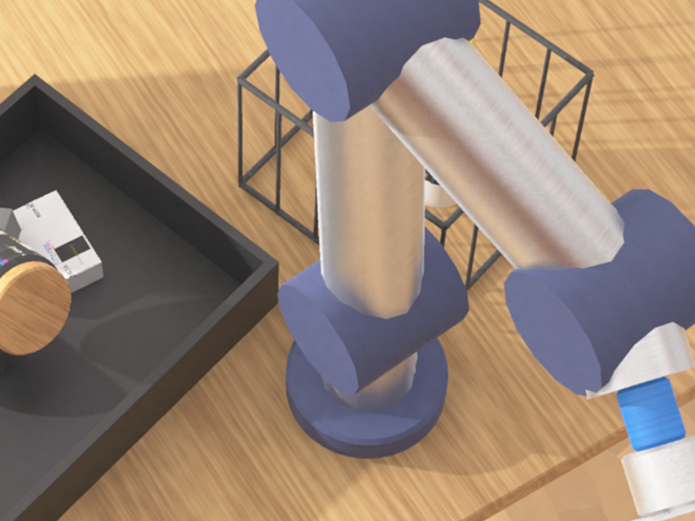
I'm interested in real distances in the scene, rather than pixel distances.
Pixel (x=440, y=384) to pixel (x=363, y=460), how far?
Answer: 9 centimetres
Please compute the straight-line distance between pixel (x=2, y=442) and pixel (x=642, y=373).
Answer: 64 centimetres
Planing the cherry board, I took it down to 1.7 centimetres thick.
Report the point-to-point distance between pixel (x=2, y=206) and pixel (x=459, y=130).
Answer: 67 centimetres
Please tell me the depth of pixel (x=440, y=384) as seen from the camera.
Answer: 214 centimetres
